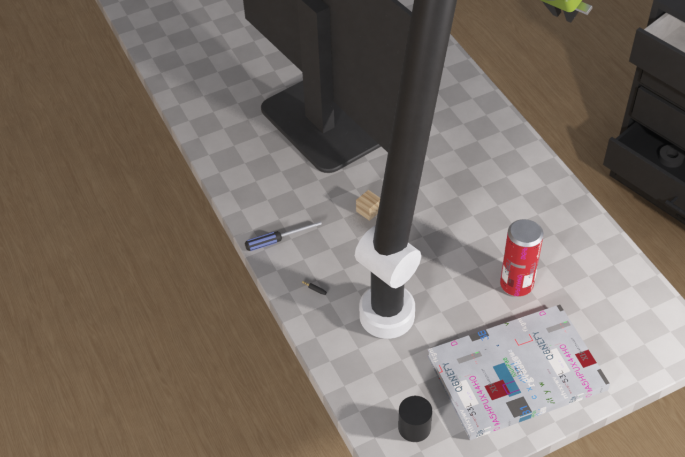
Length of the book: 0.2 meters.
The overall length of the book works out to 0.2 meters.
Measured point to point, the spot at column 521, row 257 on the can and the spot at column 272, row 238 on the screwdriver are 0.4 meters apart.
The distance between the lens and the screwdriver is 1.5 meters.
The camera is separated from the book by 1.4 meters.
